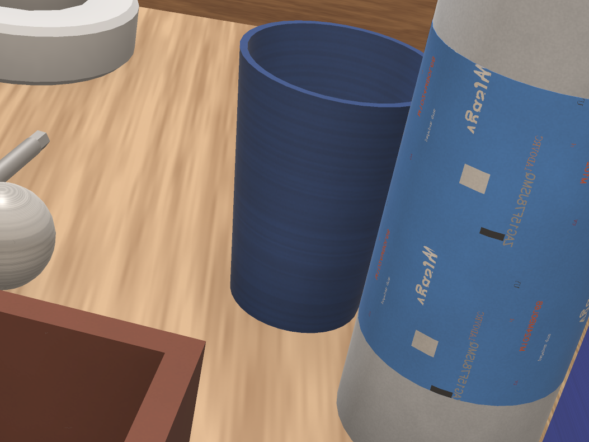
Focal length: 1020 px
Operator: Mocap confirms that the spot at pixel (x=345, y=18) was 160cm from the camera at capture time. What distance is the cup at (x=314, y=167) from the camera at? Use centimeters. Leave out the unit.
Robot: 46.8
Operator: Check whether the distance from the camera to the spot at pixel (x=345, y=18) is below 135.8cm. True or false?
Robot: false
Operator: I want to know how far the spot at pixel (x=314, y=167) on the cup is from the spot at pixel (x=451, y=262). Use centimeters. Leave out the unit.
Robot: 9.7
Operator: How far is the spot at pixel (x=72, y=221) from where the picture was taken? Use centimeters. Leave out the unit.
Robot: 58.1
